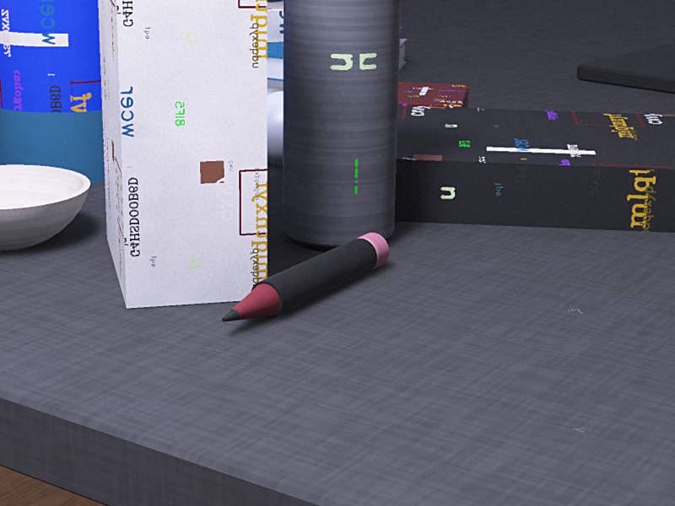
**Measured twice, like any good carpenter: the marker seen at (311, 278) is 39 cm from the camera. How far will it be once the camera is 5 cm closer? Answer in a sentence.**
That would be 34 cm.

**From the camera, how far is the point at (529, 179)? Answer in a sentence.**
The point at (529, 179) has a depth from the camera of 47 cm.

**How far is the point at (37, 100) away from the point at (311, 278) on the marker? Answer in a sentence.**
Between the point at (311, 278) on the marker and the point at (37, 100), the distance is 17.4 cm.

